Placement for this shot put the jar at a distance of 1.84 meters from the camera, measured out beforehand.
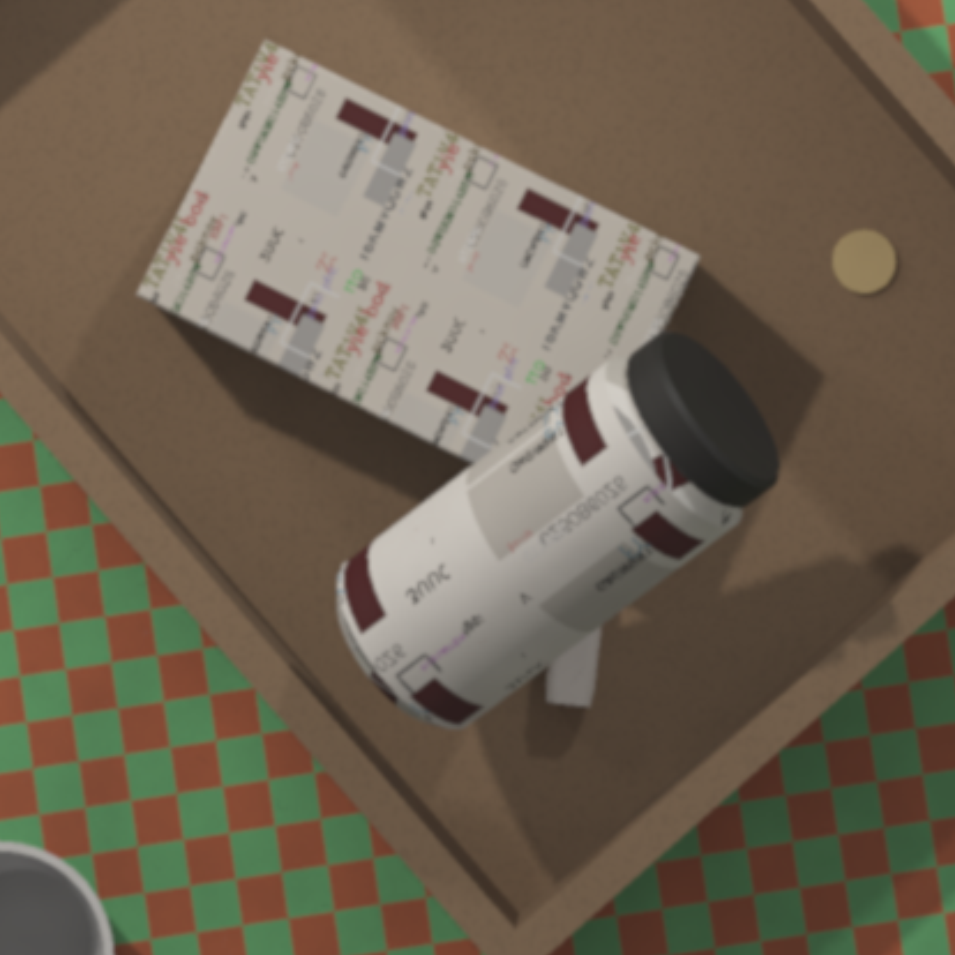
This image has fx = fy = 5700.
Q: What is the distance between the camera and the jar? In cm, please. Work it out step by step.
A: Depth ≈ 184.0 cm (as stated)
No estimate is needed, so the answer is 184.0 cm.
